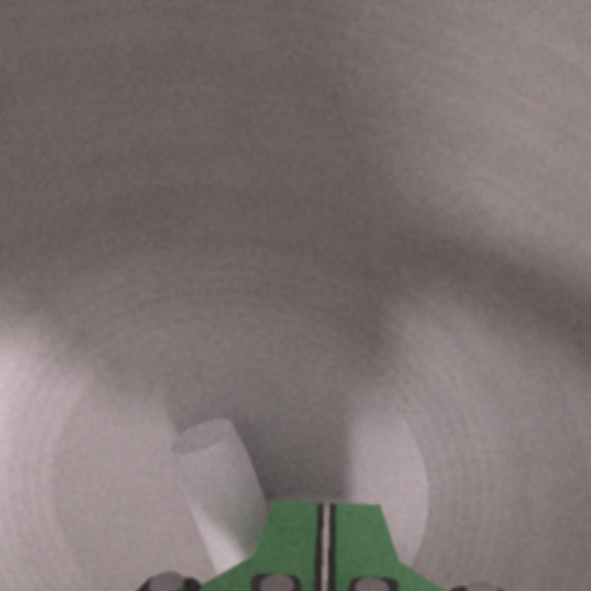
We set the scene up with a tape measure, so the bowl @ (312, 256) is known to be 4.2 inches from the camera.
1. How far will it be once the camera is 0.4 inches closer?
Going by the figure you gave, it's 3.8 inches.
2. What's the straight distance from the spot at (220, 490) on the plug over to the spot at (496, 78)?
3.1 inches
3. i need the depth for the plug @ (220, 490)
The depth is 4.4 inches.
